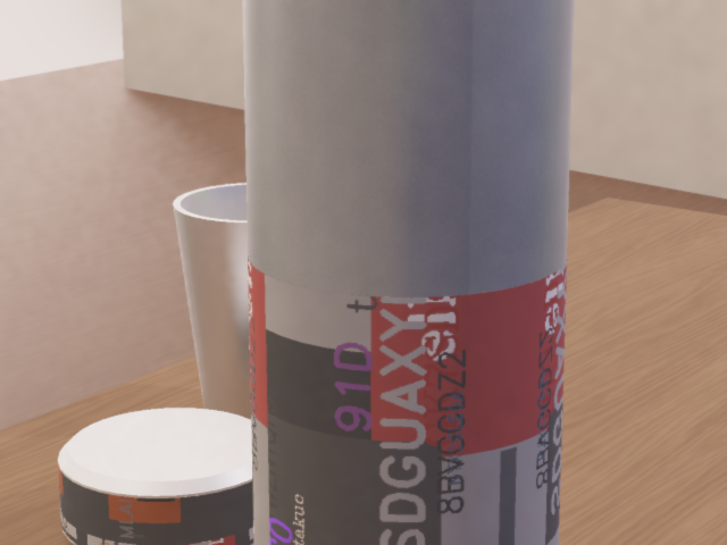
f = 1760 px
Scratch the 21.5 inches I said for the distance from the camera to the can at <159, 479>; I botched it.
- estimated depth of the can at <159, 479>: 25.2 inches
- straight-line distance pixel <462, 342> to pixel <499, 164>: 1.8 inches
